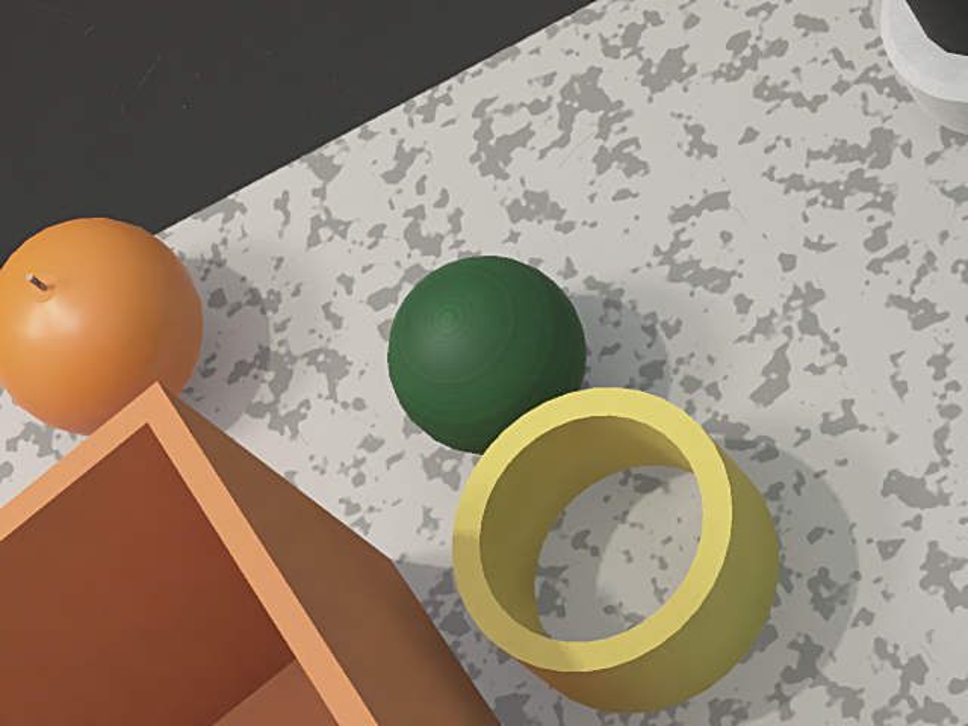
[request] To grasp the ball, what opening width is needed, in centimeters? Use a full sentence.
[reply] The span of the ball from edge to edge is 6.5 cm.
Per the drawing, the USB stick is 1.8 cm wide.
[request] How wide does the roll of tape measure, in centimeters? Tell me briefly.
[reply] The roll of tape measures 10.6 cm across.
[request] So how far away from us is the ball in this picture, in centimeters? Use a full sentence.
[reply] The ball has a depth from the camera of 104.5 cm.
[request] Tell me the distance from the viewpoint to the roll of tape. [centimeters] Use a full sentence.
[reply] Measured from the camera, the roll of tape is 106.7 cm away.
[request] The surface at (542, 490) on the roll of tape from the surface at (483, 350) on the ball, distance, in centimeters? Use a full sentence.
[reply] The segment joining the surface at (542, 490) on the roll of tape and the surface at (483, 350) on the ball has a length of 5.5 cm.
